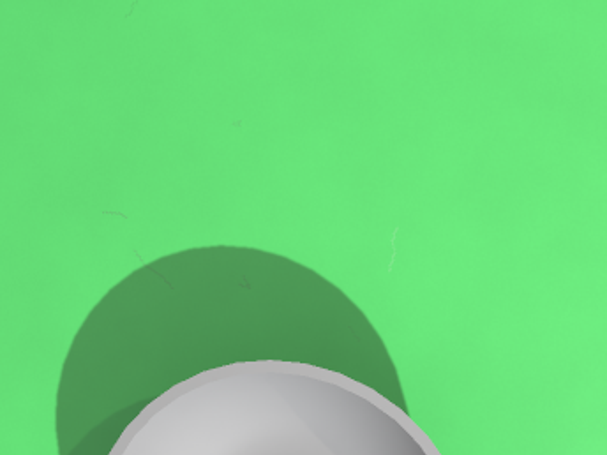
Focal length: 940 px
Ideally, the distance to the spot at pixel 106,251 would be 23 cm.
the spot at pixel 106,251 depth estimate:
27 cm
